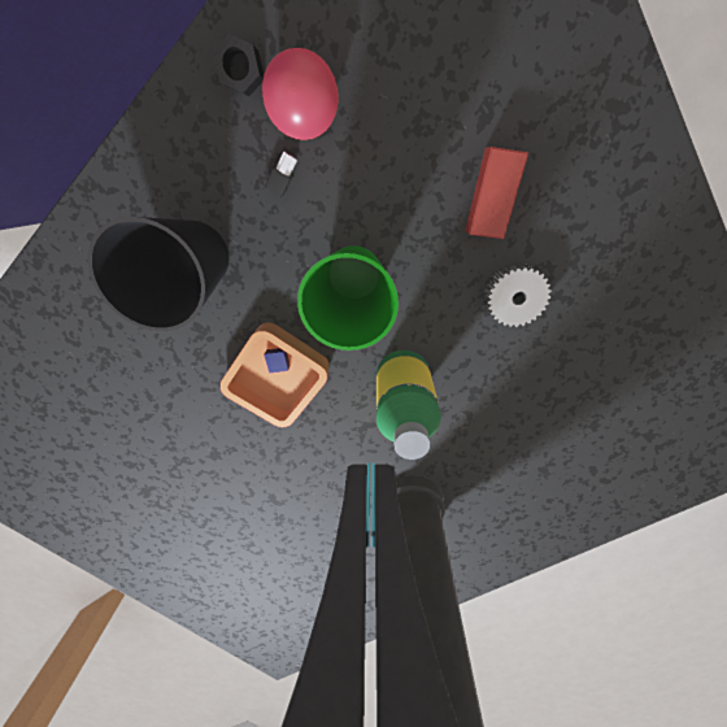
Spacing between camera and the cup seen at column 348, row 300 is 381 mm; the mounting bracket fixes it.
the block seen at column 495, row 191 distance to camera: 320 mm
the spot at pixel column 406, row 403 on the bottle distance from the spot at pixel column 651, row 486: 396 mm
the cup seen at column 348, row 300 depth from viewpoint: 381 mm
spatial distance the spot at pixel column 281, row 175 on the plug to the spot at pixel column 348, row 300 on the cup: 126 mm
